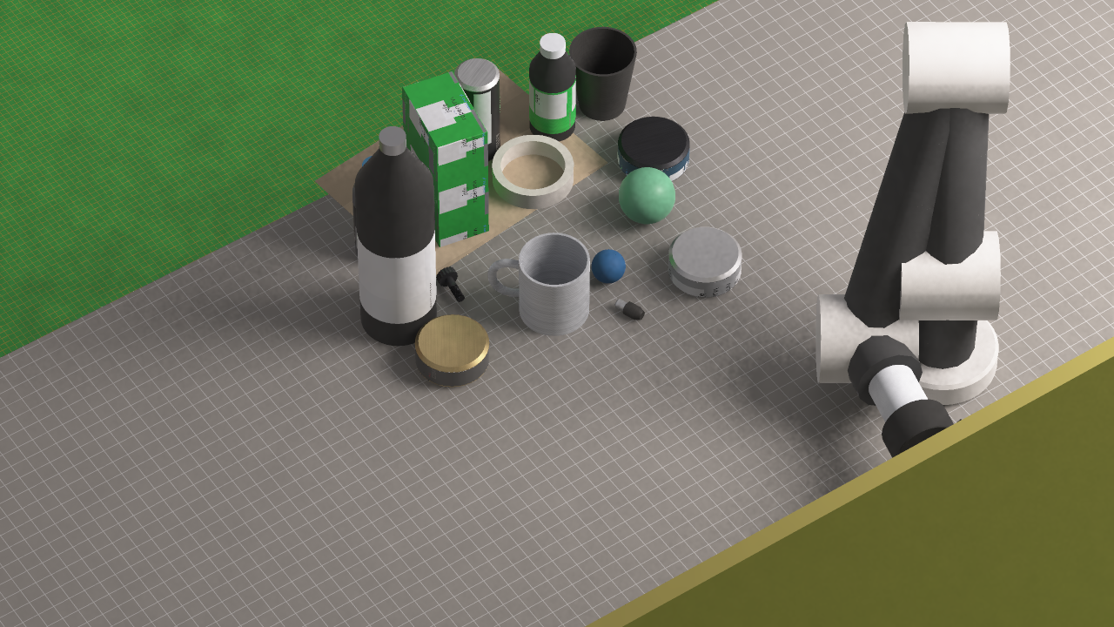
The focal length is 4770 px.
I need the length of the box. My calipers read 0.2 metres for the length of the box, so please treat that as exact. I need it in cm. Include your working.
Physical size ~ 20.0 cm (your figure)
Answer: 20.0 cm
